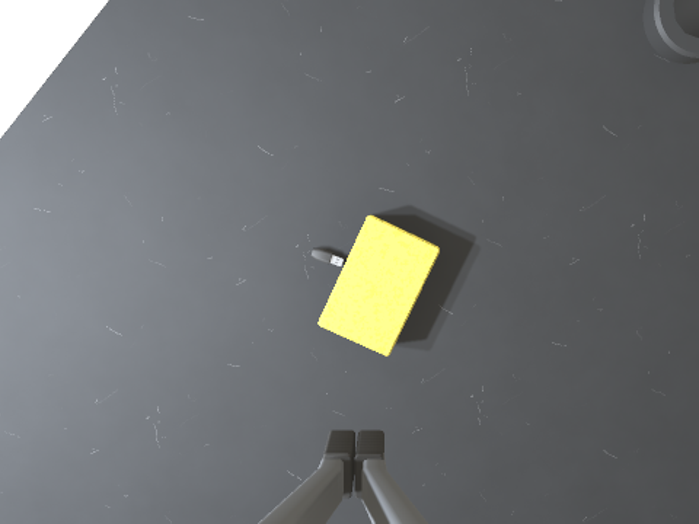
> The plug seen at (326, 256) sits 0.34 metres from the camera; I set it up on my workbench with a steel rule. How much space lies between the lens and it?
0.34 metres
